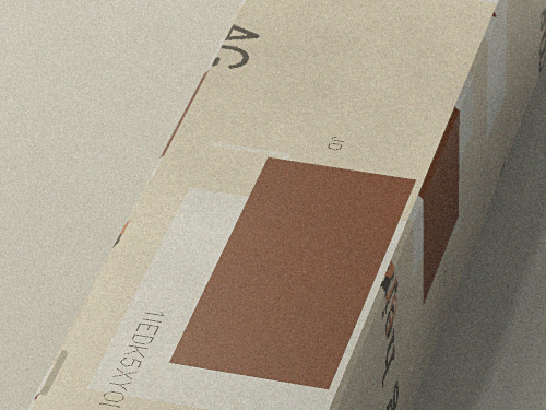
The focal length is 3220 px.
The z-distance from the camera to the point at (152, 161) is 21.8 in.
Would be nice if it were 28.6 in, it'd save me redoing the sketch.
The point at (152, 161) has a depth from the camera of 21.8 in.
